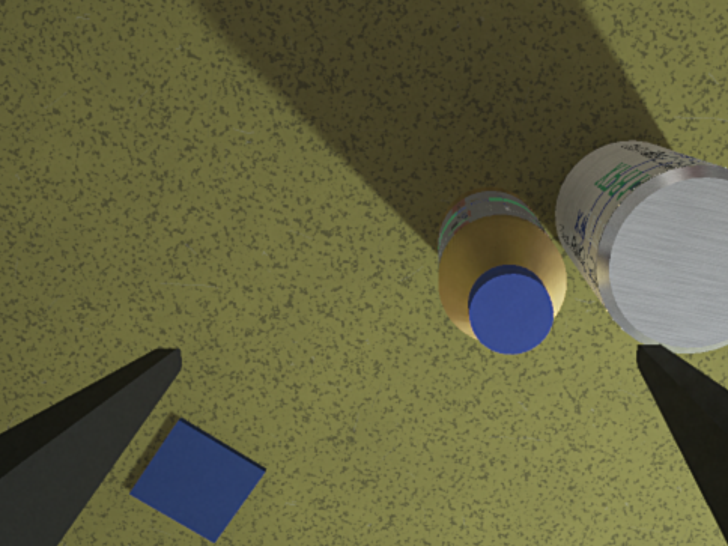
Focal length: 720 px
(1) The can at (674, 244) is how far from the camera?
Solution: 255 mm.
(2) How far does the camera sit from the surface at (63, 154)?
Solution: 385 mm.
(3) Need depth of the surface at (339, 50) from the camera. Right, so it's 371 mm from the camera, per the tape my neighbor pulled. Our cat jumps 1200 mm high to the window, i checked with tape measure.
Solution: 371 mm.
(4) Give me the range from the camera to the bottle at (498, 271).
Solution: 262 mm.
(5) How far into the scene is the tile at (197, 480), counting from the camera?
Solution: 442 mm.
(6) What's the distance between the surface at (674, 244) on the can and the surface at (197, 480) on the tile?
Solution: 310 mm.
